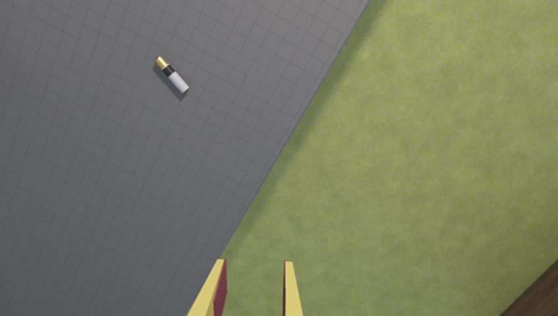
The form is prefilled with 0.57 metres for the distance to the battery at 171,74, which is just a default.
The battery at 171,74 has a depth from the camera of 0.39 metres.
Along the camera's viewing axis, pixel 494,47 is 1.041 metres out.
